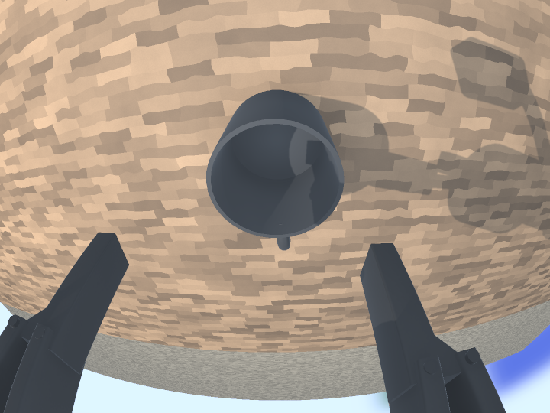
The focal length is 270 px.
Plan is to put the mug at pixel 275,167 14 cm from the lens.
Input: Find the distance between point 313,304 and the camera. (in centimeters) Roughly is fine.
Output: 37
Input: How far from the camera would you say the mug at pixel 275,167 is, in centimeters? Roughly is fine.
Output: 24
